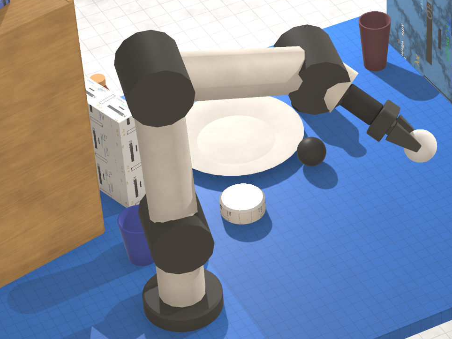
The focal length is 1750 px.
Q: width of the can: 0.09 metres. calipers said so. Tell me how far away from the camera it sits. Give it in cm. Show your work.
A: Real span = 9.0 cm (your figure)
Edges: (220, 205), (265, 202)
Span in the image = √((265 − 220)² + (205 − 202)²) = 45 px
Depth = focal length × real span / span in the image = 1750 × 9.0 / 45 = 350.0 cm
